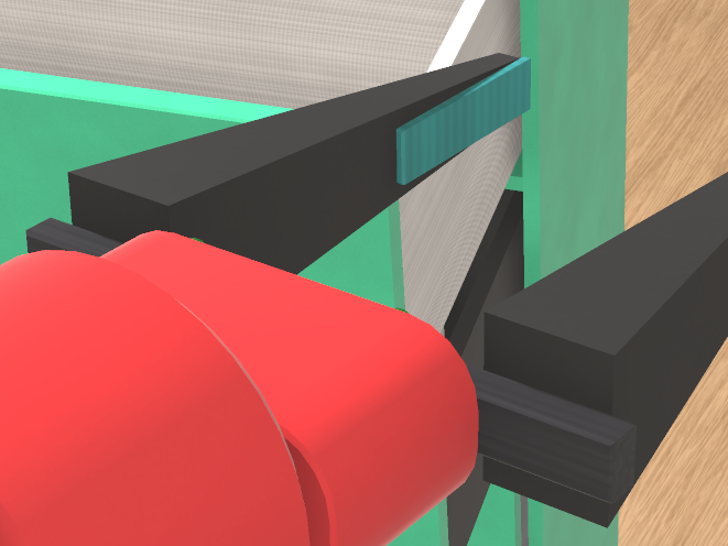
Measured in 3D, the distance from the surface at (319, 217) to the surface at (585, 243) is 76.8 cm.
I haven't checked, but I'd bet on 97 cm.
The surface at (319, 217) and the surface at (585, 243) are 76.8 cm apart.
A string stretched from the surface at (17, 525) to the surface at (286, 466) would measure 3.7 cm.
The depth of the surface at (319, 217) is 33.1 cm.
